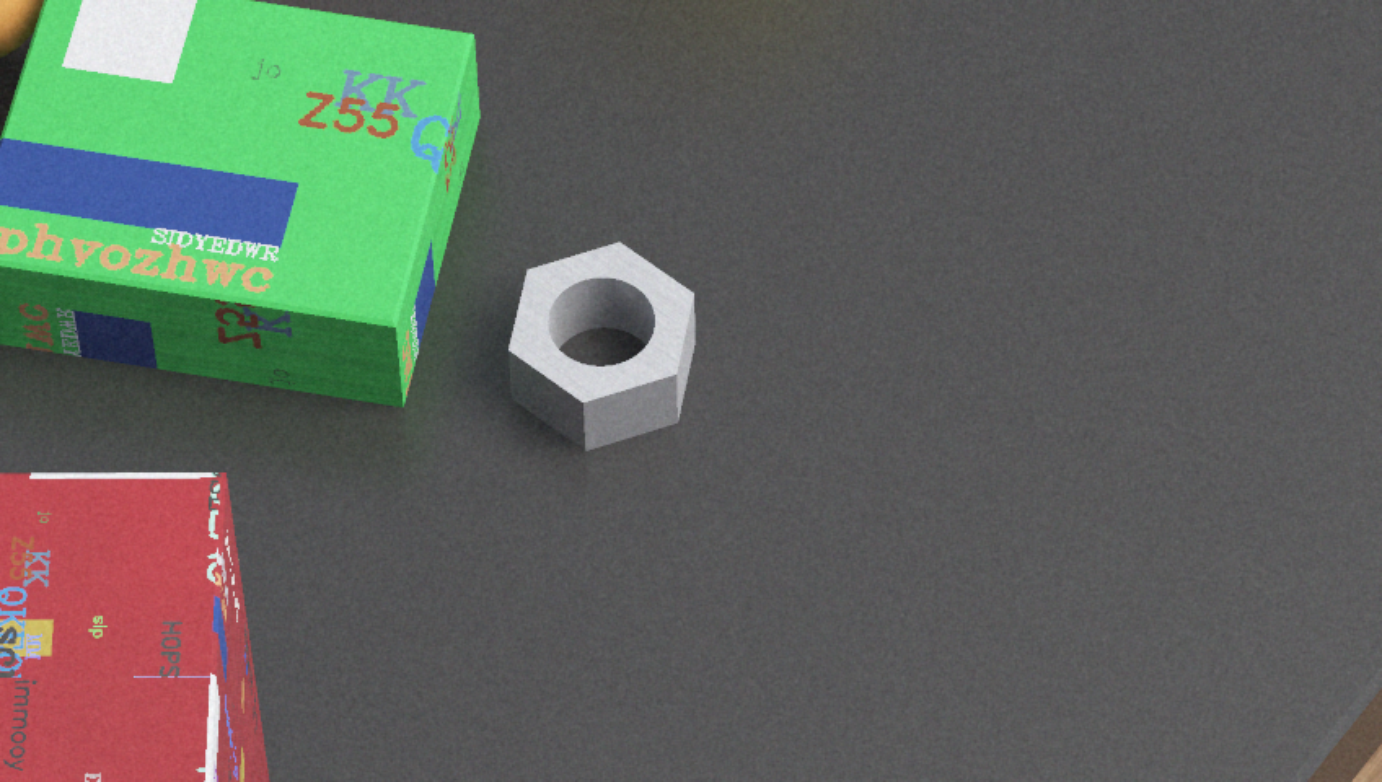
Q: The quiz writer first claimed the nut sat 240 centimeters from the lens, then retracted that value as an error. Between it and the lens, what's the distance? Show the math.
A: Actual size ≈ 3.4 cm
Endpoints: (513, 327), (690, 365)
Apparent size = √((690 - 513)² + (365 - 327)²) = 181 px
Focal length ≈ 6060 px
Depth = focal length × actual size / apparent size = 6060 × 3.4 / 181 = 113.8 cm
